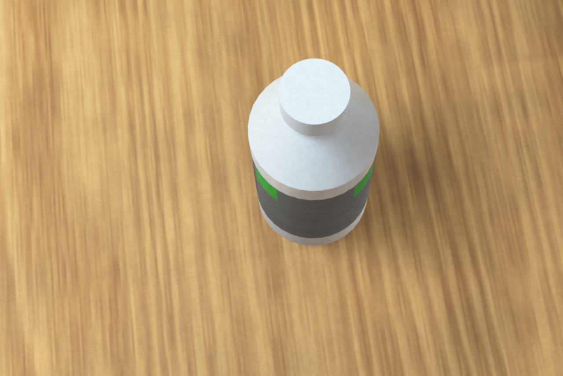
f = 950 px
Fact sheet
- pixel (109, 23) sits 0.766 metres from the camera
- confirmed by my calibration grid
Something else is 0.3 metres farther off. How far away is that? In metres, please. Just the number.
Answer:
1.066
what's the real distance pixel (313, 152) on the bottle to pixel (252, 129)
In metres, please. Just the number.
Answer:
0.049
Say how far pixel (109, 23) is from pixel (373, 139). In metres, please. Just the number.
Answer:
0.285
